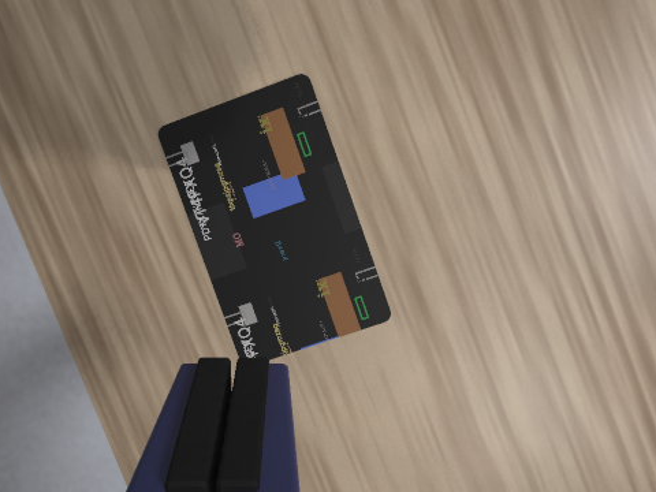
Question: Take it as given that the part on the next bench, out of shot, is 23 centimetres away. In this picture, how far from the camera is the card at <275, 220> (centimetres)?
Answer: Approx. 20.1 centimetres

